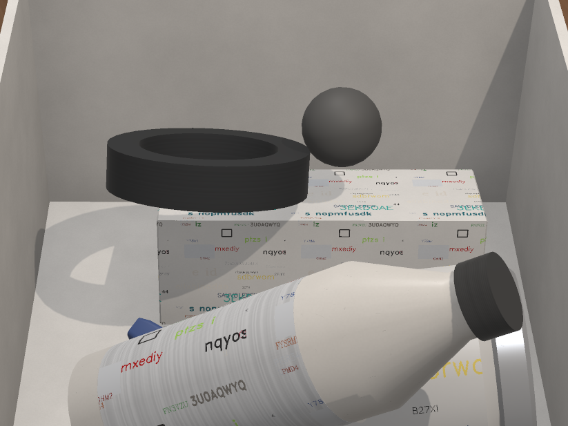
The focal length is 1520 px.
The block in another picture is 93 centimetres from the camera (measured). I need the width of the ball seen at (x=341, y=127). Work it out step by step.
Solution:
Depth: about 80.3 cm
Endpoints: (301, 127), (381, 127)
Apparent size = 381 - 301 = 80 px
True size = depth * apparent size / focal length = 80.3 * 80 / 1520 = 4.2 cm
